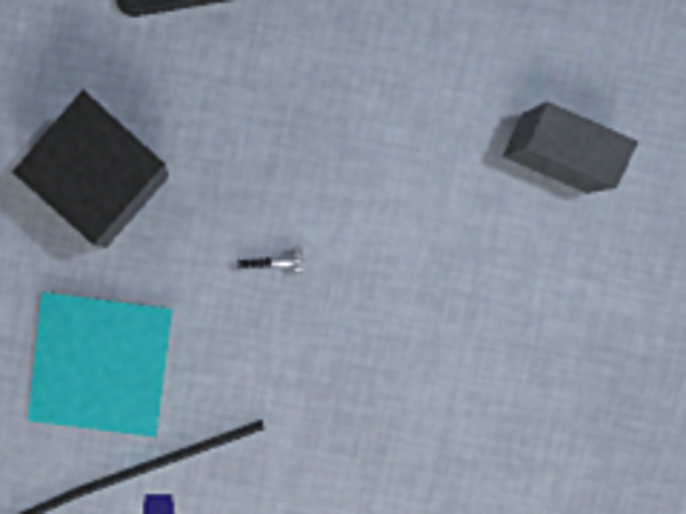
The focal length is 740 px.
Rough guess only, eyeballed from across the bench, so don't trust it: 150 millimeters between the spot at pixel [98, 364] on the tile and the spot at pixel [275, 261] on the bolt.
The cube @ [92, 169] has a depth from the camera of 337 millimeters.
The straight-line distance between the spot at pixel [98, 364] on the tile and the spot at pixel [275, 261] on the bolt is 111 millimeters.
